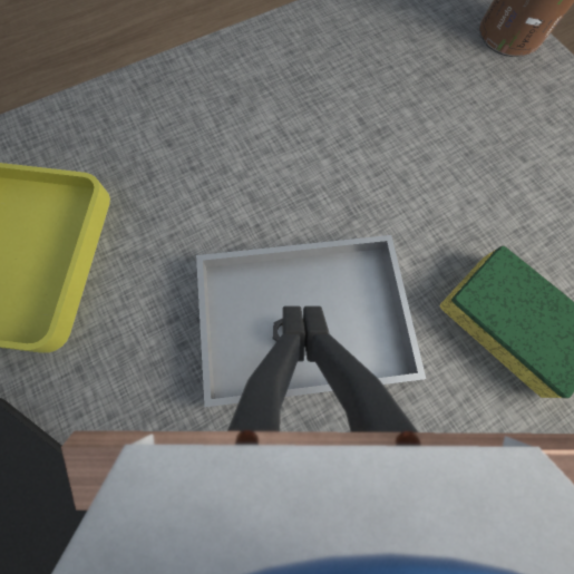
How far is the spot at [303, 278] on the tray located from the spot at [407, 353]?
3.9 inches

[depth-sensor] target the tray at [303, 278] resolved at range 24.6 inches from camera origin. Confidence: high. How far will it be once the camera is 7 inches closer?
17.6 inches

